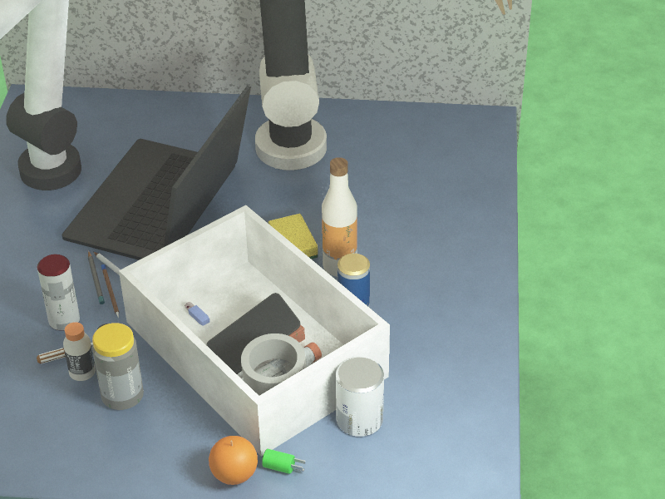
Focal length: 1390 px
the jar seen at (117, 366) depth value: 2.14 m
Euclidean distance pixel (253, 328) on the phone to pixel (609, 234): 1.62 m
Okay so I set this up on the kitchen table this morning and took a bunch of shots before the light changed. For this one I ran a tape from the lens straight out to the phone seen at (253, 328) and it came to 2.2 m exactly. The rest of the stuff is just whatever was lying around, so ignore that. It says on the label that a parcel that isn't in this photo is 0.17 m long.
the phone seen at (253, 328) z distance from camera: 2.2 m
